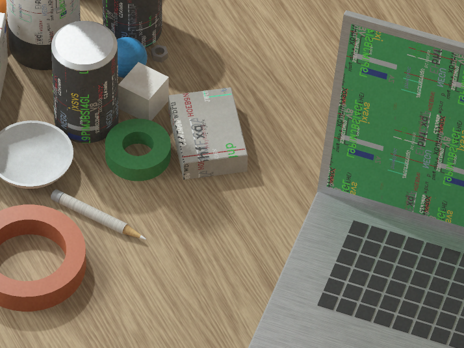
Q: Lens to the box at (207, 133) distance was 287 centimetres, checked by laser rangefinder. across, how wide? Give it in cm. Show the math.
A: Depth ≈ 287.0 cm (from the question)
Edges: (175, 140), (240, 126)
Apparent span = √((240 - 175)² + (140 - 126)²) = 66 px
Focal length ≈ 2830 px
Physical span = depth × apparent span / focal length = 287.0 × 66 / 2830 = 6.7 cm
